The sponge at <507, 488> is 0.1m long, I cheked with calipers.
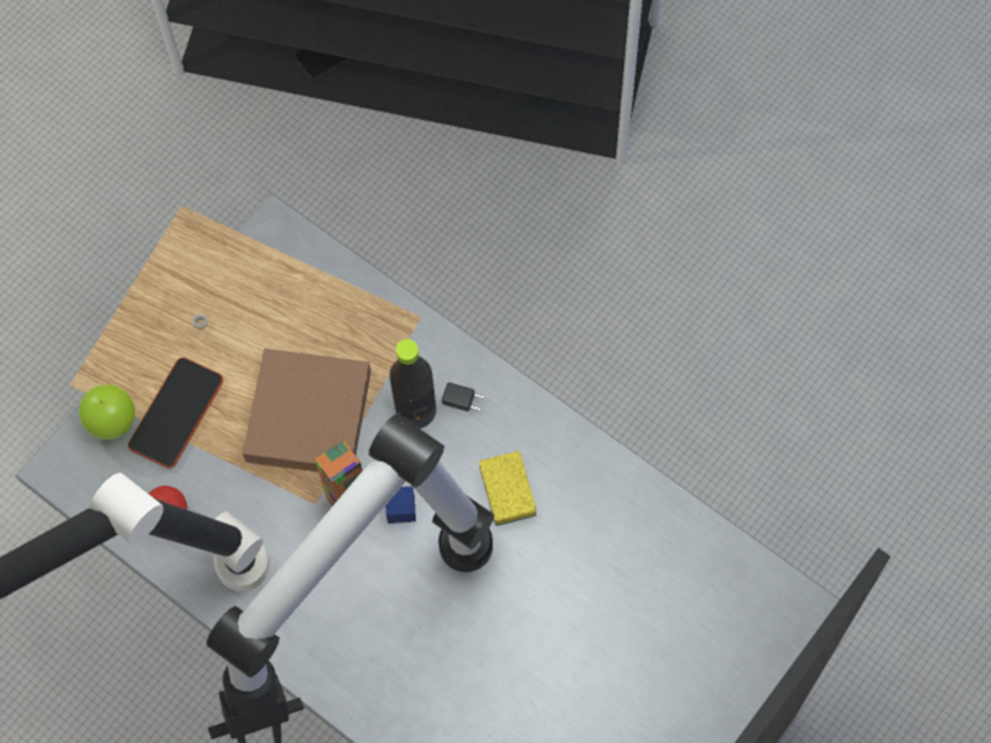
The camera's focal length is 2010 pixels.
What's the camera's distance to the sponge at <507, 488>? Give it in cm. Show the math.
True size = 10.0 cm (given)
Opposite edges: (499, 456), (516, 520)
Apparent size = √((516 - 499)² + (520 - 456)²) = 66 px
Distance from the camera = focal length · true size / apparent size = 2010 · 10.0 / 66 = 304.5 cm
